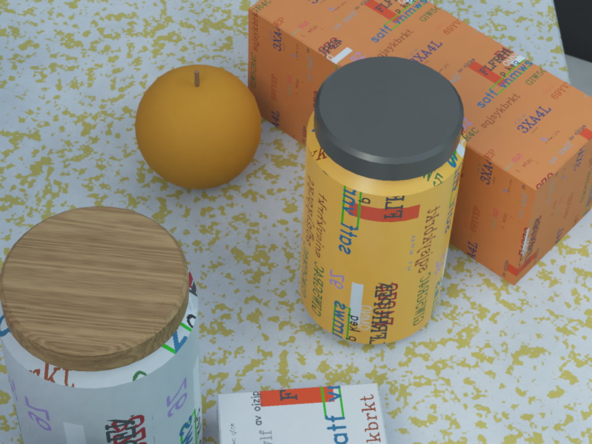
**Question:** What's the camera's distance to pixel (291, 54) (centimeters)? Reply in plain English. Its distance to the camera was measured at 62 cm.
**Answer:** 62 cm, going by the figure you gave.

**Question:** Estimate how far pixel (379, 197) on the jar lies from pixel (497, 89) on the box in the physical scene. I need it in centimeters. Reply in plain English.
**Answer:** It comes to 10.6 cm.

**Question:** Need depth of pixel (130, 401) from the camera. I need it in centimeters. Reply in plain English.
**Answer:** The camera is 47.6 cm from pixel (130, 401).

